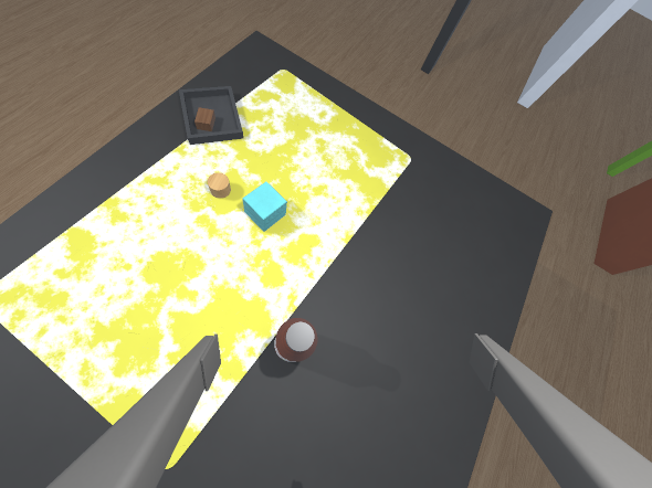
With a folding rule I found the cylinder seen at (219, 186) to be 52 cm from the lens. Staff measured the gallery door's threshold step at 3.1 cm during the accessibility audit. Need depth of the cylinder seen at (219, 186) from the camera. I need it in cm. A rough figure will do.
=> No need to estimate: it's 52 cm.
